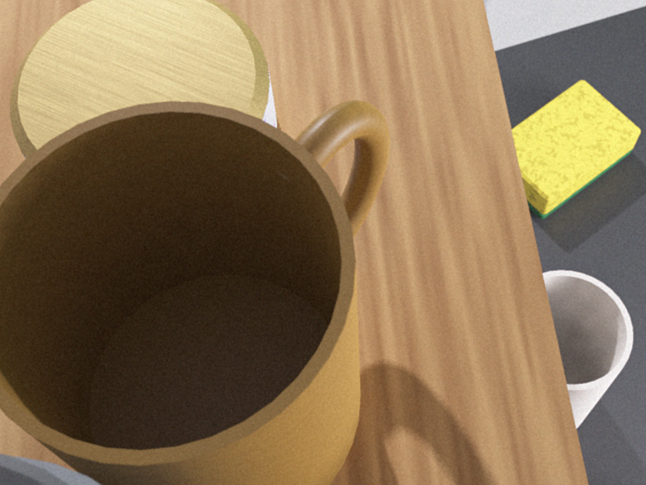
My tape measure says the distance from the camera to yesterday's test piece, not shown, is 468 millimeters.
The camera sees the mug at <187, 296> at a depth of 297 millimeters.
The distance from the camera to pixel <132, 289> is 285 millimeters.
